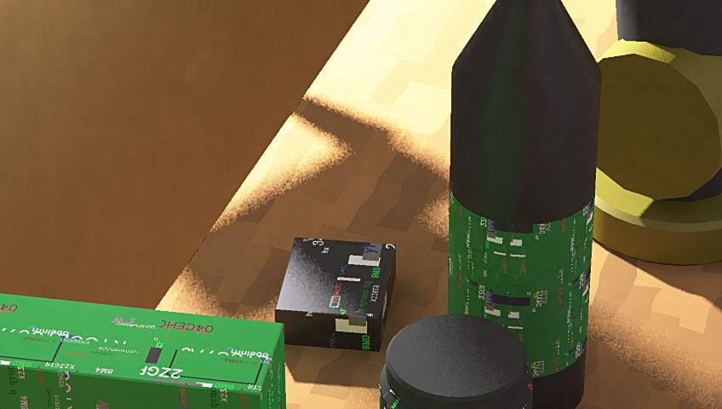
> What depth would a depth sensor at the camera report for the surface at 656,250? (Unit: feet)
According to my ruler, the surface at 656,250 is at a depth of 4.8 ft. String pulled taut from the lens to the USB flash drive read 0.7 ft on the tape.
4.8 ft
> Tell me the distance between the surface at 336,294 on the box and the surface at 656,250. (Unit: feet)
0.7 ft
